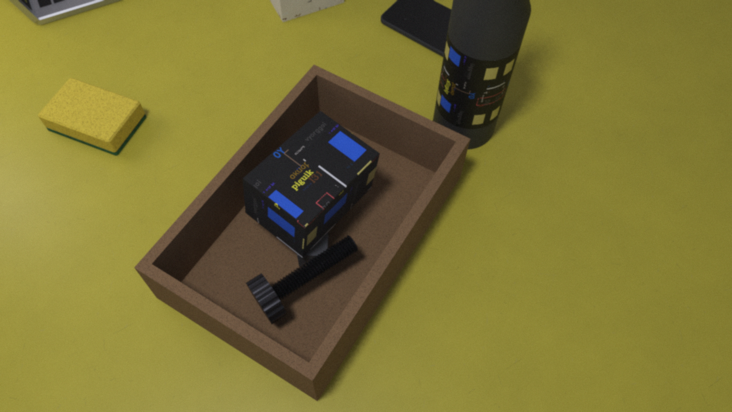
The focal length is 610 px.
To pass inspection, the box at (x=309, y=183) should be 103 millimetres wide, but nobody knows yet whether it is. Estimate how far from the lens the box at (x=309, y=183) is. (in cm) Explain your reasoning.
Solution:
Physical size ~ 13.0 cm
Endpoints: (264, 227), (354, 135)
Apparent size = sqrt((354 - 264)**2 + (227 - 135)**2) = 129 px
Distance from the camera = focal length * physical size / apparent size = 610 * 13.0 / 129 = 61.5 cm
